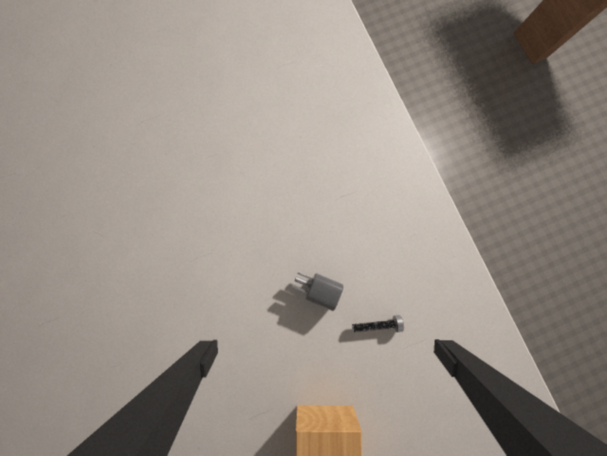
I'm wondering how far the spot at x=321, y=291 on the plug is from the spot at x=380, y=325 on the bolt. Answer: 6.5 centimeters
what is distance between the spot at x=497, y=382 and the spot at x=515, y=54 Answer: 150.6 centimeters
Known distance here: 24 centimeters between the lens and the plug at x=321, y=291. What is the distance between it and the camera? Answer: 24 centimeters
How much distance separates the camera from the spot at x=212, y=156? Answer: 28.2 centimeters
